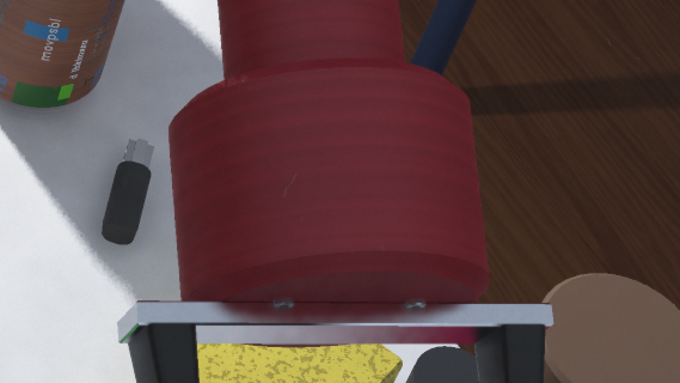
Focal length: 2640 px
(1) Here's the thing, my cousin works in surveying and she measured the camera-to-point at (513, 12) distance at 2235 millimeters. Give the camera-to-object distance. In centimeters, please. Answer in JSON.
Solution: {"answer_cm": 223.5}
